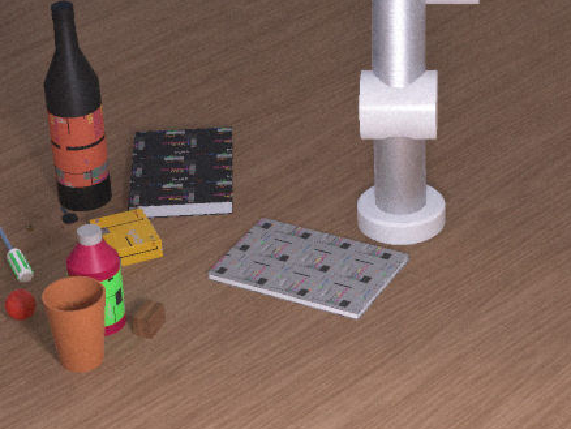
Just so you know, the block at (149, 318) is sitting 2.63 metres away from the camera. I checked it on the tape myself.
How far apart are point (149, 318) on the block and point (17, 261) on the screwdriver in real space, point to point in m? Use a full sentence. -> Between point (149, 318) on the block and point (17, 261) on the screwdriver, the distance is 0.28 metres.
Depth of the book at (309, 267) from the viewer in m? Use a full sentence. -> The camera sees the book at (309, 267) at a depth of 2.76 metres.
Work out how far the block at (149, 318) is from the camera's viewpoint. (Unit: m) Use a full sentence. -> The block at (149, 318) sits 2.63 metres from the camera.
